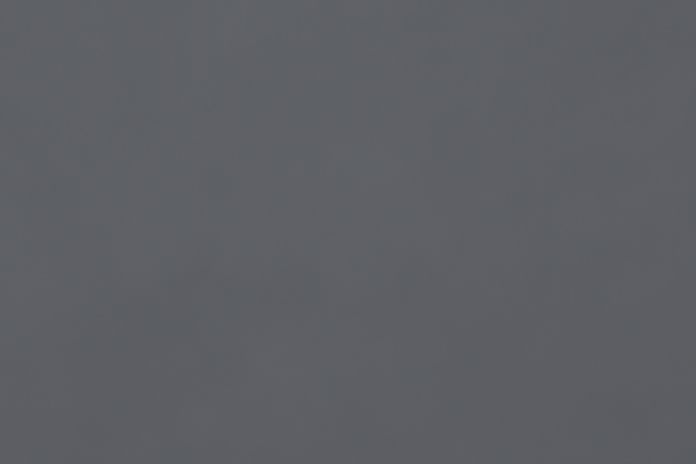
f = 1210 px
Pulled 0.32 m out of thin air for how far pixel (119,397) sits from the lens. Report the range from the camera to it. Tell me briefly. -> Roughly 0.356 m from the viewpoint.
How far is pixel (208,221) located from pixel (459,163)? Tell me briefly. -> Somewhere around 0.073 m.
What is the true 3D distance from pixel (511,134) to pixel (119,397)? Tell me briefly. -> 0.138 m or so.
